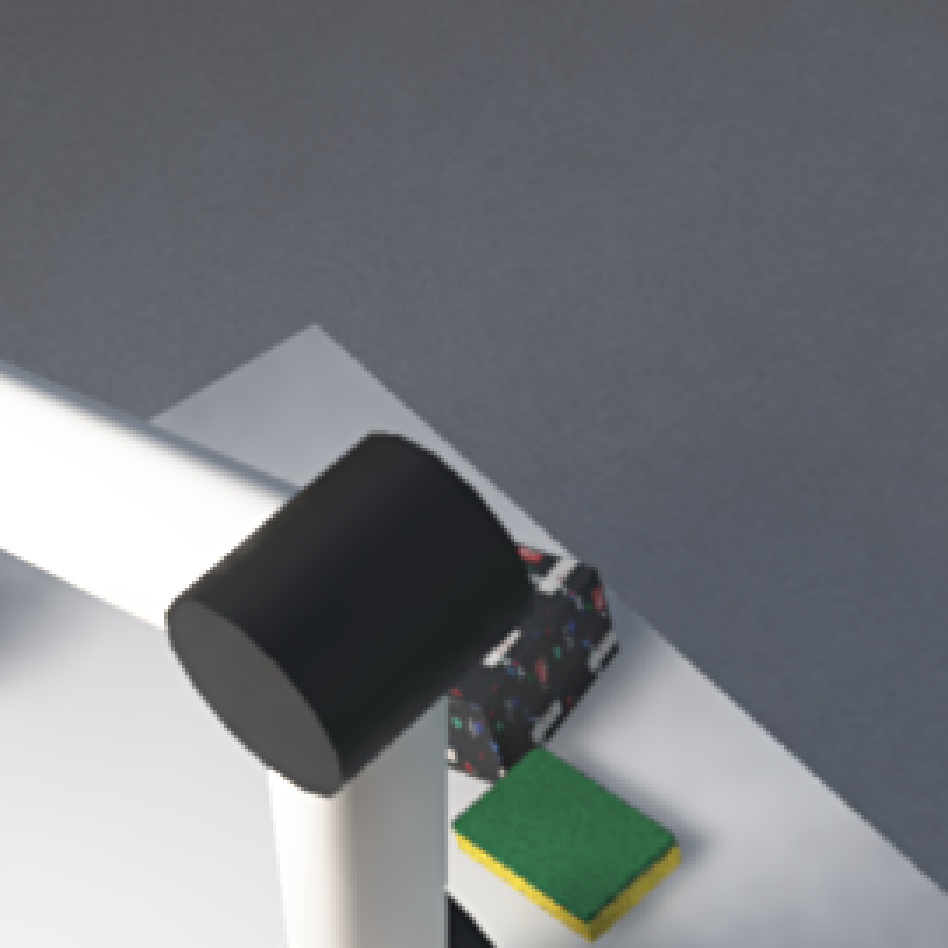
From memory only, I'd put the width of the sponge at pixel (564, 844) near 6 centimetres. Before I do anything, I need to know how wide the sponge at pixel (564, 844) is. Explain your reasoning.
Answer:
Distance: about 154.1 cm
Edge pixels: (526, 897), (603, 789)
Size in pixels = sqrt((603 - 526)^2 + (897 - 789)^2) = 133 px
Focal length: about 2760 px
Actual size = distance * size in pixels / focal length = 154.1 * 133 / 2760 = 7.4 cm
